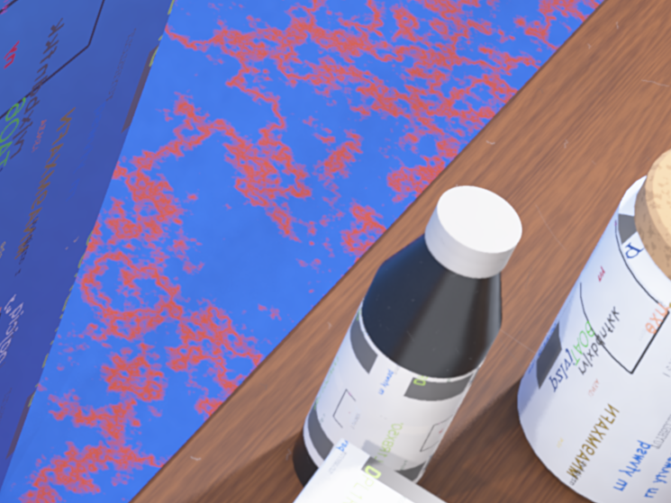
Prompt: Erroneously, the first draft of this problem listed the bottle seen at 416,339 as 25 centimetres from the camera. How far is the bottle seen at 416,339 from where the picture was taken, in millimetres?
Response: 889 mm.

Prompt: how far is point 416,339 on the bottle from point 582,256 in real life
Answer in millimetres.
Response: About 217 mm.

